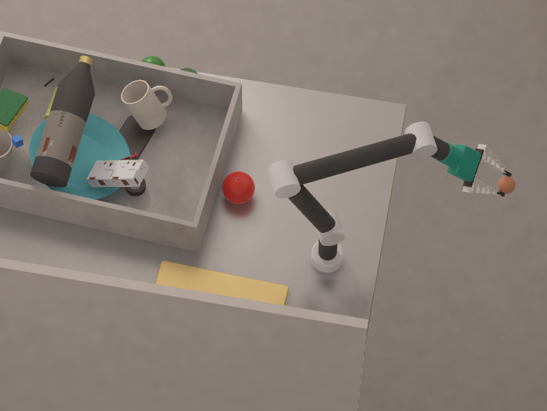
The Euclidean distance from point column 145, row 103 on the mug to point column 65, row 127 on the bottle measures 22 cm.
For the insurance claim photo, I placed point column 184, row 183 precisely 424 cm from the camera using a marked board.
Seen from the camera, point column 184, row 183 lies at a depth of 424 cm.
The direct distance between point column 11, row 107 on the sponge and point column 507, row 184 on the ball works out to 117 cm.
